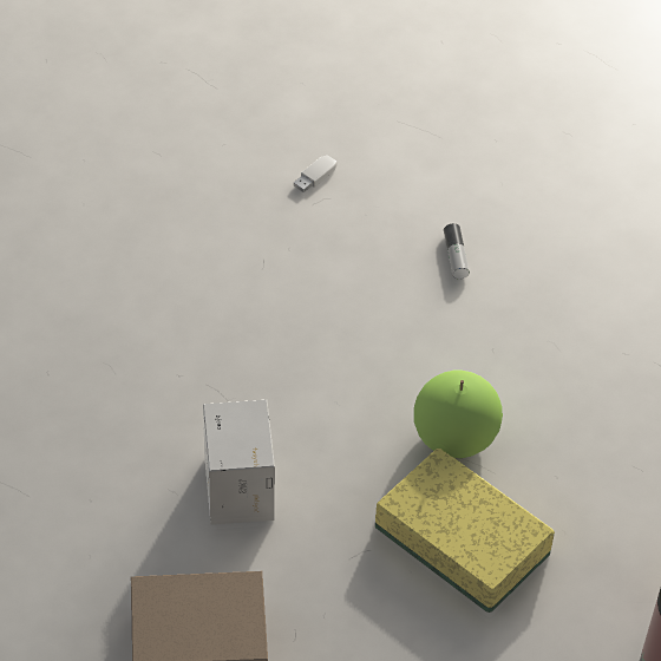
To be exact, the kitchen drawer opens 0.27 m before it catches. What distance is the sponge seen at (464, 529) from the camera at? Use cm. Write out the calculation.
Real size ≈ 7.9 cm
Edge pixels: (432, 570), (494, 487)
Size in the image = √((494 - 432)² + (570 - 487)²) = 104 px
Focal length ≈ 2100 px
Distance from the camera = focal length · real size / size in the image = 2100 · 7.9 / 104 = 159.5 cm
